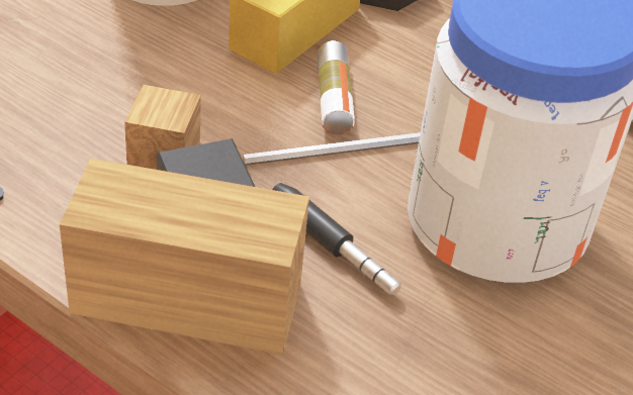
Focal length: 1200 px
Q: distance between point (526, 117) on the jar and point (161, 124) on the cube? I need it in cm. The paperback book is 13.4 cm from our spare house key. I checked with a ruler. 15.5
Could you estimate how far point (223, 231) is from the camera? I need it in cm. 41.7
